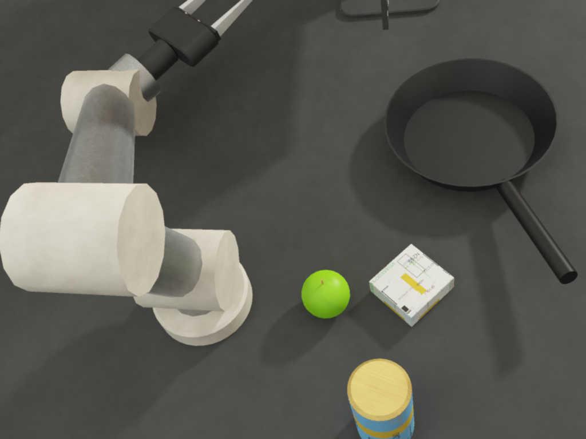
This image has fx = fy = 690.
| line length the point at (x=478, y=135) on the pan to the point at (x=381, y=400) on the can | 18.6 inches. |
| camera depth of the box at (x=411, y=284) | 34.2 inches. |
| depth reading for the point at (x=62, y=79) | 48.8 inches. |
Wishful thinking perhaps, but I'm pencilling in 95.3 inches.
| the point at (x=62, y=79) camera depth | 48.8 inches. |
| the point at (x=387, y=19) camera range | 38.6 inches. |
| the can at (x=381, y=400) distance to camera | 27.4 inches. |
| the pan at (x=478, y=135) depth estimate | 39.7 inches. |
